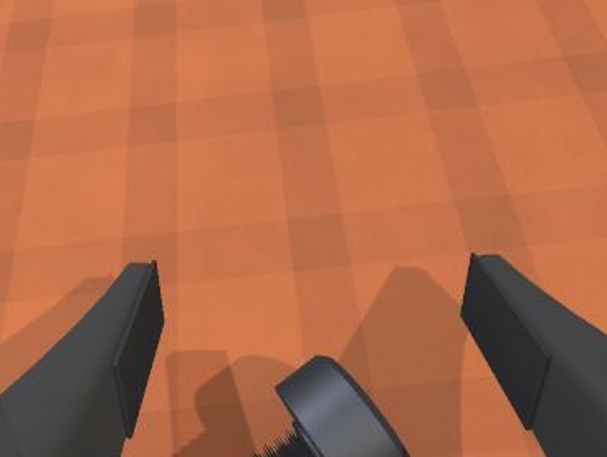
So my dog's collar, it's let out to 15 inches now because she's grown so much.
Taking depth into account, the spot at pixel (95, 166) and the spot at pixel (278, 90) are 2.5 inches apart.
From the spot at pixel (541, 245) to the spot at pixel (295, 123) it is 3 inches.
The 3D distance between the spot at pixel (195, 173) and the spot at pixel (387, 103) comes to 2.5 inches.
